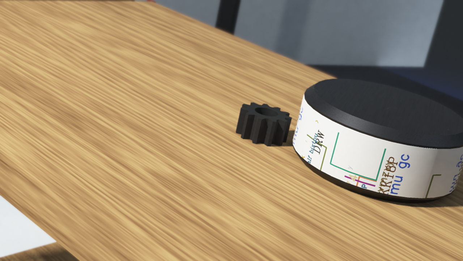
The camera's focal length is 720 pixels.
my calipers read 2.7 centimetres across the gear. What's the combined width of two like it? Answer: It works out to 5.4 centimetres.
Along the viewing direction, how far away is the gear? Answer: It's 37.1 centimetres away.
